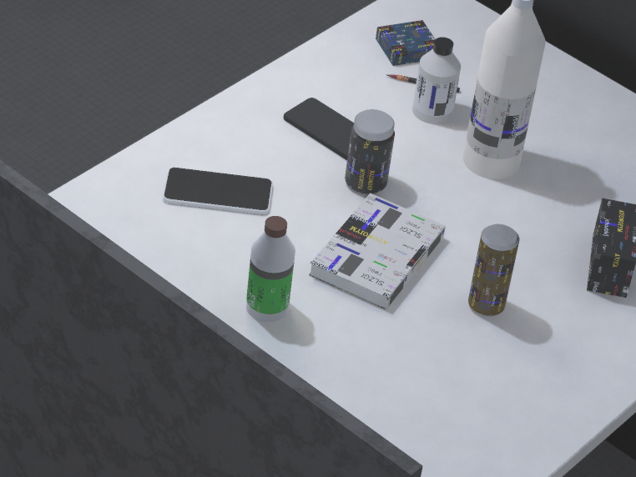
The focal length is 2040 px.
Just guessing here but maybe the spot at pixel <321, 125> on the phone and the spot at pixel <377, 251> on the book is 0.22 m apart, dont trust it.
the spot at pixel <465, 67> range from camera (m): 3.28
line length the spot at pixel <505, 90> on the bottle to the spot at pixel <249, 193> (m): 0.4
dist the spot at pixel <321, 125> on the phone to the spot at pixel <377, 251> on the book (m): 0.31
